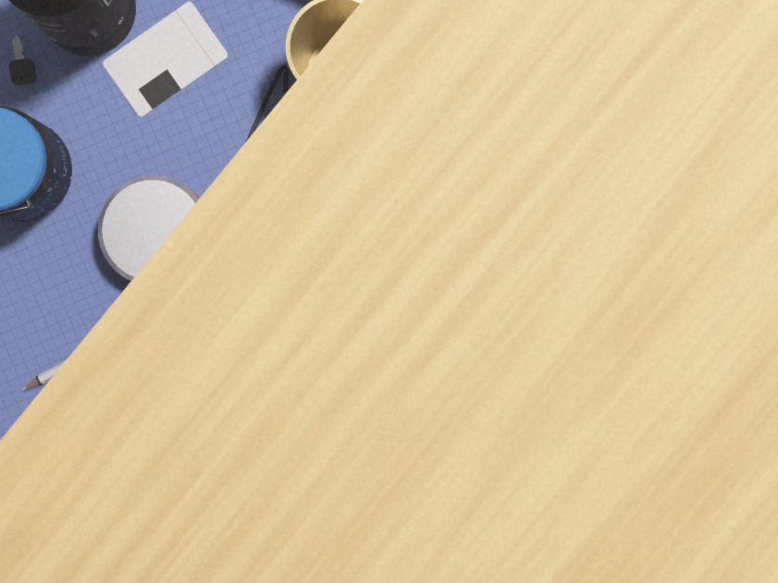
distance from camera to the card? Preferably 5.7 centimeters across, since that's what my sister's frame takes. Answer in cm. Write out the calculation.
Physical size ≈ 5.3 cm
Endpoints: (146, 32), (184, 86)
Apparent size = √((184 − 146)² + (86 − 32)²) = 66 px
Focal length ≈ 1350 px
Distance = focal length × physical size / apparent size = 1350 × 5.3 / 66 = 108.4 cm
